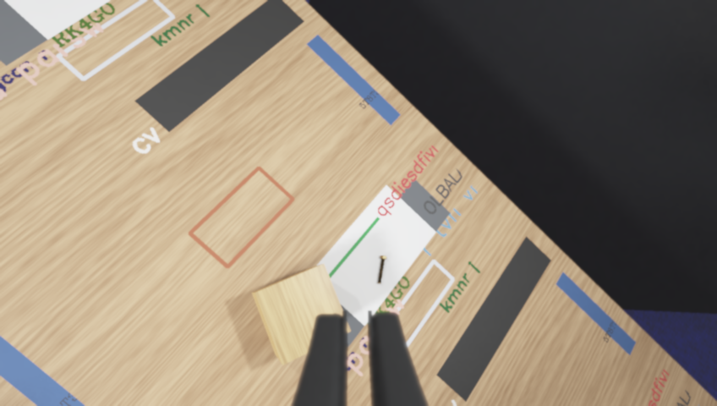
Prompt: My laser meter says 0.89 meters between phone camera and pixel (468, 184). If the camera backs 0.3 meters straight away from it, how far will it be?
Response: 1.19 meters

